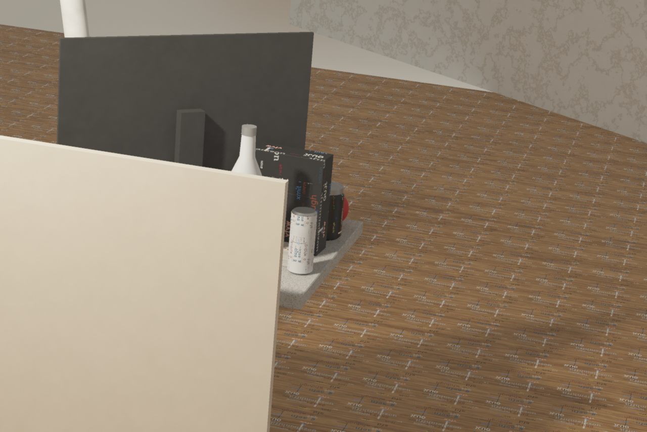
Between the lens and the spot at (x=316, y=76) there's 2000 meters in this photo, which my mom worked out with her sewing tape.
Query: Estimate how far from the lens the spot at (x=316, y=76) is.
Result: It looks closer to 7.74 meters, so I'd double-check that 2000 meters.
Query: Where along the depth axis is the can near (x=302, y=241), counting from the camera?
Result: 3.11 meters.
